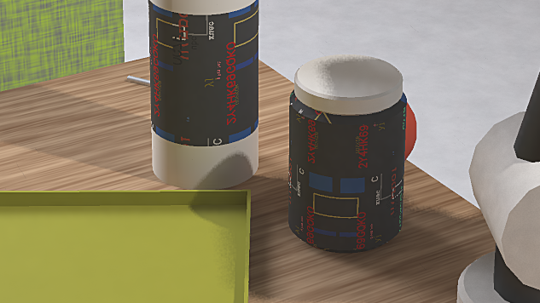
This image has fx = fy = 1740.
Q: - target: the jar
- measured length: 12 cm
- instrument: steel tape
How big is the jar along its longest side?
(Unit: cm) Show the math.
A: Physical size = 12.0 cm (as stated)
So the length is 12.0 cm.
